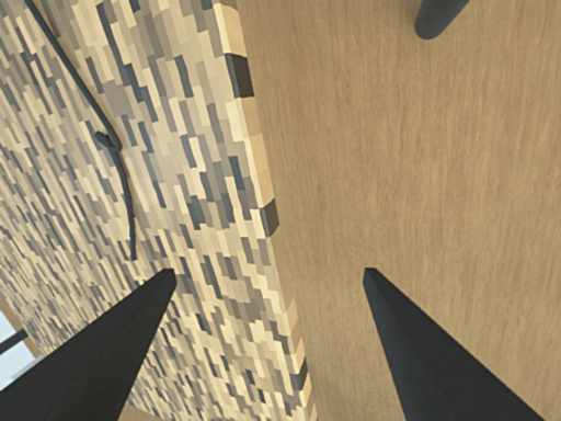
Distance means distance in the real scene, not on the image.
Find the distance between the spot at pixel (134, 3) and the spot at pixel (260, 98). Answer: around 87 centimetres
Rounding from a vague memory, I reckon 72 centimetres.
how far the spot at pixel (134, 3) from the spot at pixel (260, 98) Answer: around 87 centimetres
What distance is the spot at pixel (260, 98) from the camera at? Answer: around 103 centimetres
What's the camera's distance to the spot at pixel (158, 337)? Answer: around 41 centimetres
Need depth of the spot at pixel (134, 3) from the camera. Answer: around 21 centimetres
